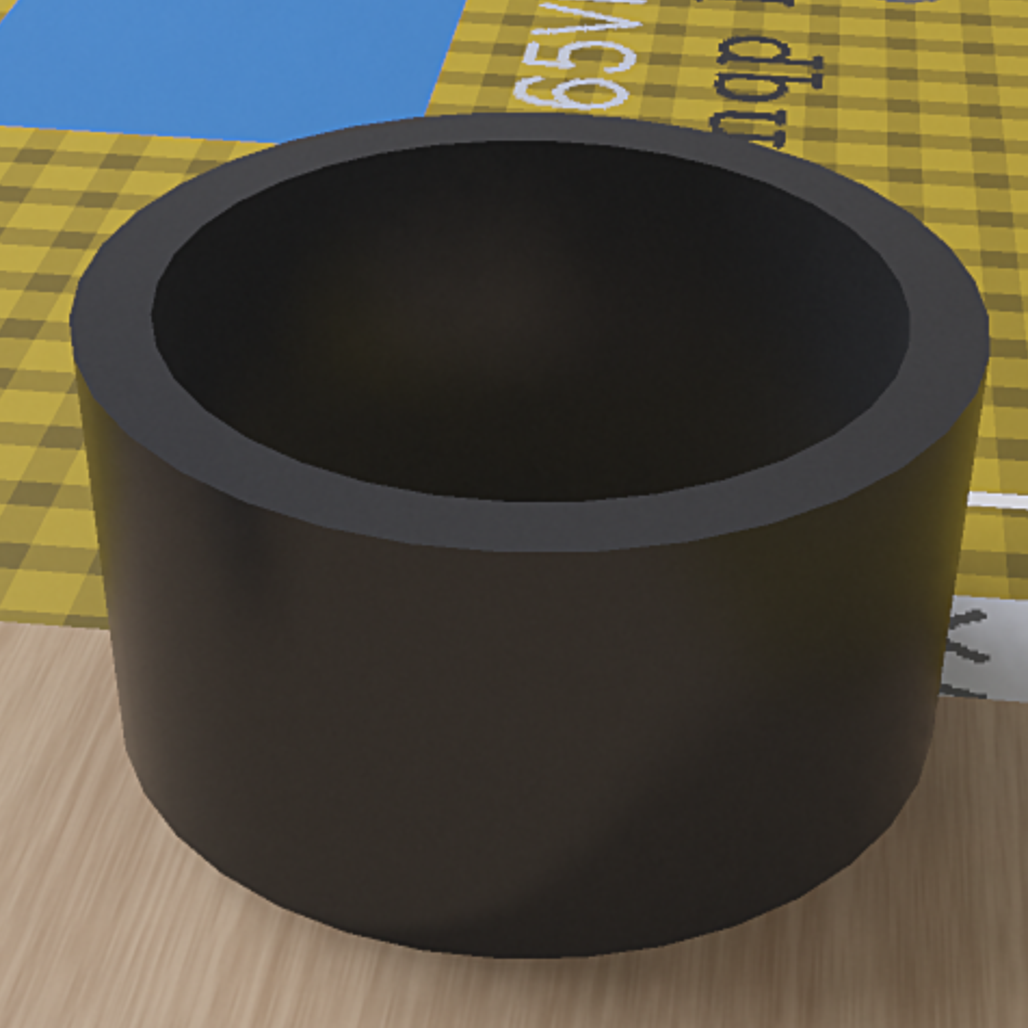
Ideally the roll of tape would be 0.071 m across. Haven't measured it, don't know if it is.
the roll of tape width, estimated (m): 0.084
